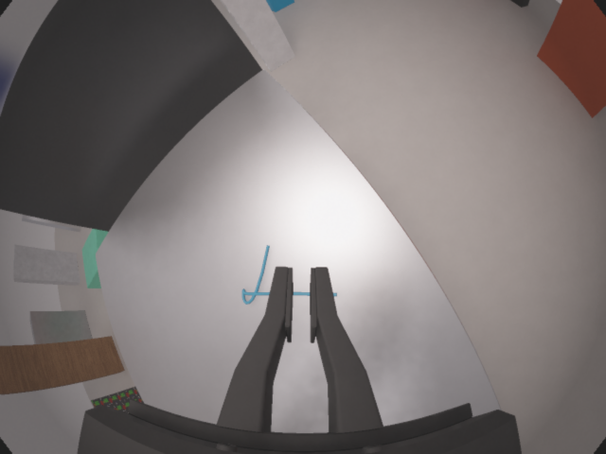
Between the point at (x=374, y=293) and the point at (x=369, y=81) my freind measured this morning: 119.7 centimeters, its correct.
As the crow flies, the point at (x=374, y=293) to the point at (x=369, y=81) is 119.7 centimeters.
